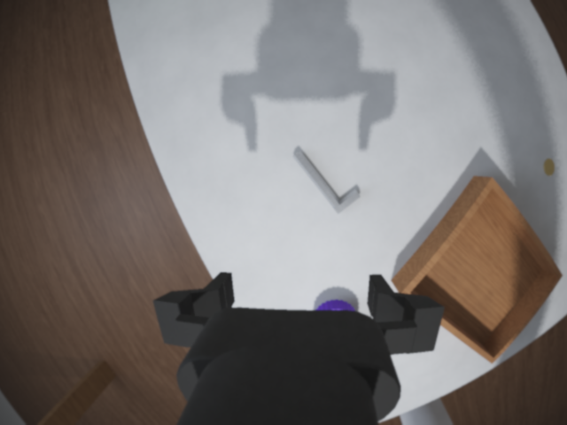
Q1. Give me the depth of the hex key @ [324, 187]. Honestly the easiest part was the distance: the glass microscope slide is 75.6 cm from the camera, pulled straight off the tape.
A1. 24.7 cm.

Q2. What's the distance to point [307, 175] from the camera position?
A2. 25.1 cm.

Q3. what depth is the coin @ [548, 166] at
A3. 21.7 cm.

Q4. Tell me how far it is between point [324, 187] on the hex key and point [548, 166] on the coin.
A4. 27.4 cm.

